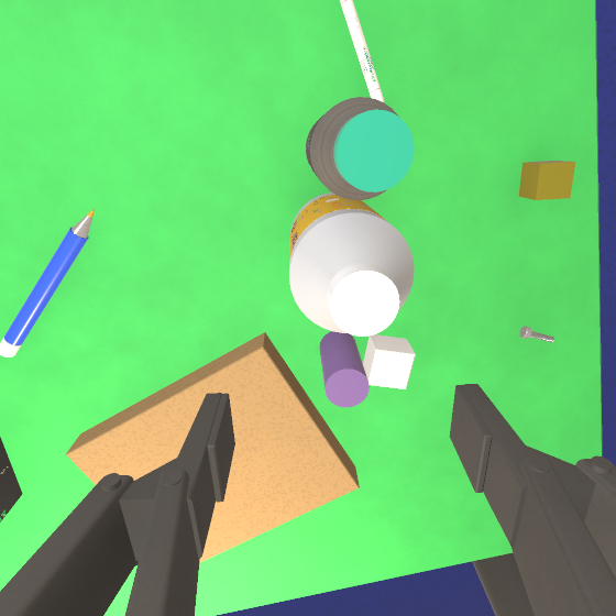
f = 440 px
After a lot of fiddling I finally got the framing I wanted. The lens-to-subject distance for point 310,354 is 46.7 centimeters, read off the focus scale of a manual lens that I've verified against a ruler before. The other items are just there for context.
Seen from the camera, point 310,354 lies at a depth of 46.7 centimeters.
